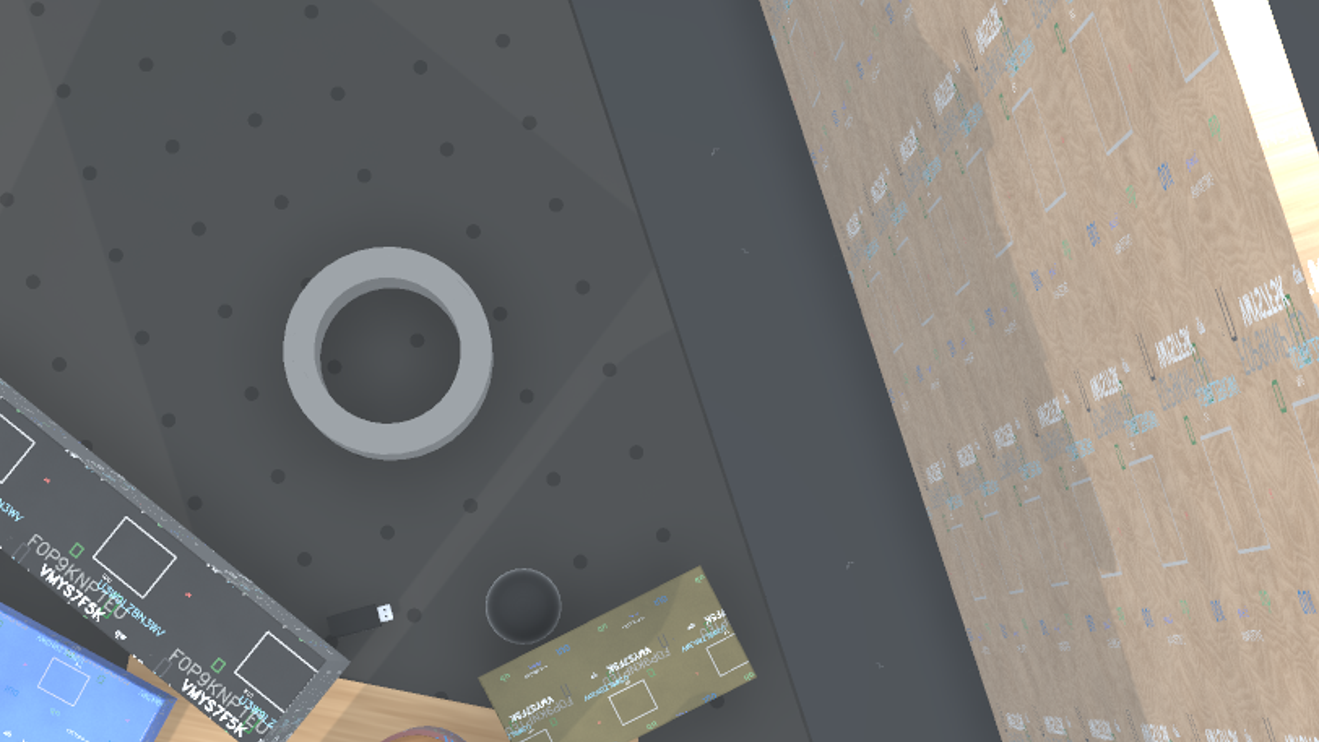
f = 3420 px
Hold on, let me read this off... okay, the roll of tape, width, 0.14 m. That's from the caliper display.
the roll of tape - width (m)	0.14
